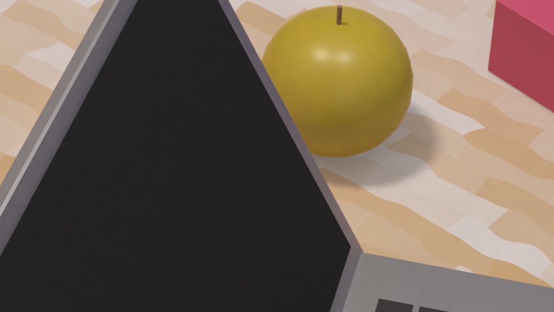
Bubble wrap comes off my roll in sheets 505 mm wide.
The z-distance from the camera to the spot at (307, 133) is 912 mm.
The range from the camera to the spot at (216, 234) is 755 mm.
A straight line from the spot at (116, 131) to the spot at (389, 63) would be 240 mm long.
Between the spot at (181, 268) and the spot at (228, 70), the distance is 106 mm.
